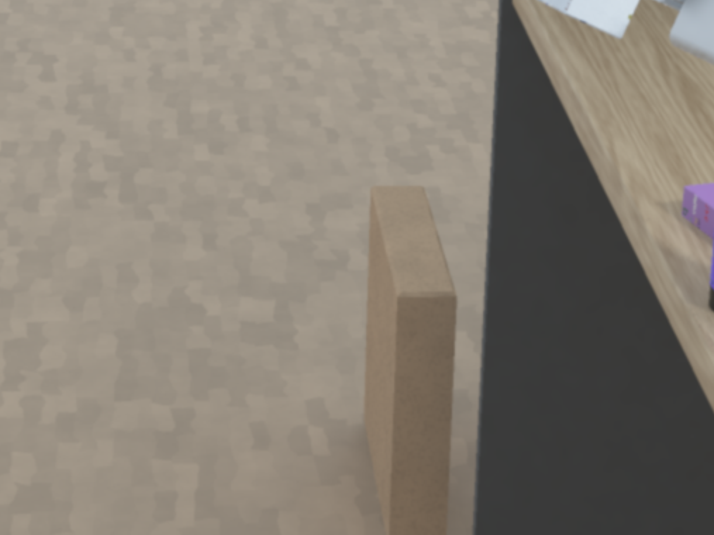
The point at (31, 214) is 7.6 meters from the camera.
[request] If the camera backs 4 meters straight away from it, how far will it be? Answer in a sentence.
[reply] Going by the figure you gave, it's 11.6 meters.
